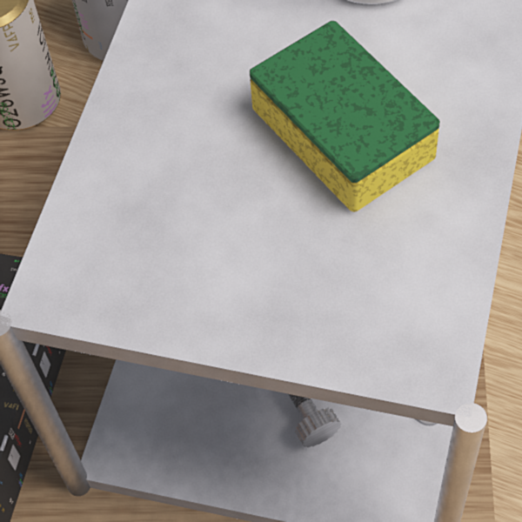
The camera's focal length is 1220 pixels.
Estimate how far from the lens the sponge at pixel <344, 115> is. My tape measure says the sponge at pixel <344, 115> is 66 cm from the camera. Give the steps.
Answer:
Depth ≈ 66.0 cm (your figure)
There's nothing to calculate: the depth is 66.0 cm.
